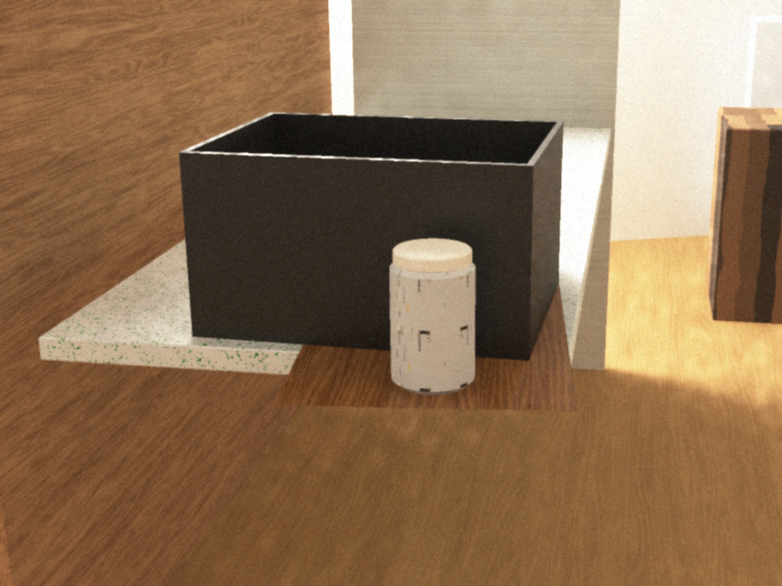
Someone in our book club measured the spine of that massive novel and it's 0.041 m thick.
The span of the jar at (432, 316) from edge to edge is 0.085 m.
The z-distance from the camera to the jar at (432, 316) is 1.156 m.
